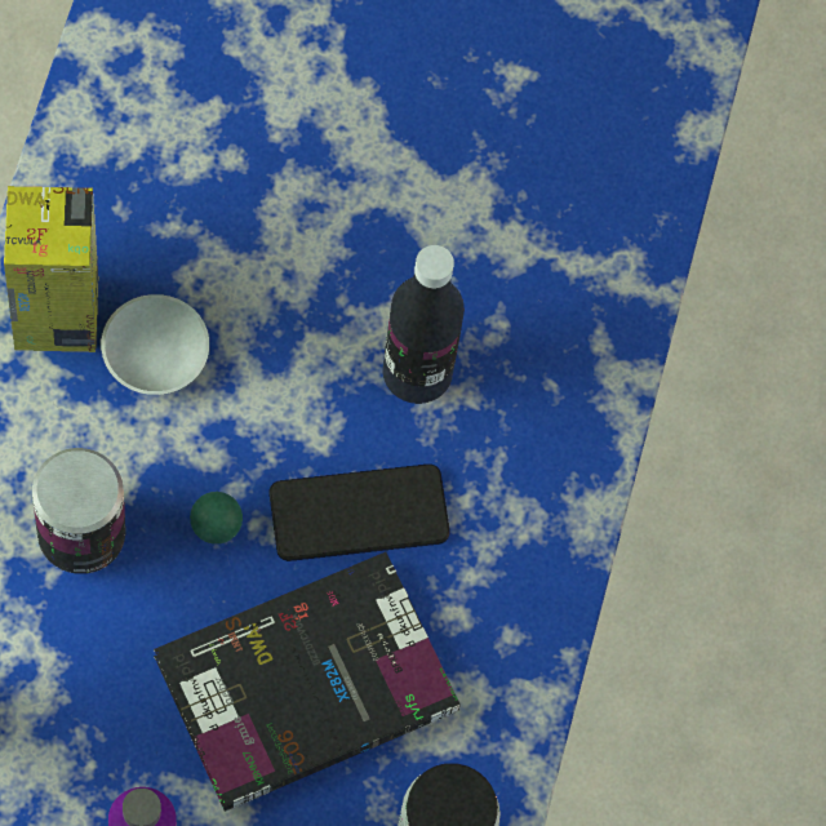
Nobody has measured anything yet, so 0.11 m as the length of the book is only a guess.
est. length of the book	0.21 m
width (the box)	0.08 m
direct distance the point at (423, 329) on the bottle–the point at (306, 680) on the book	0.3 m
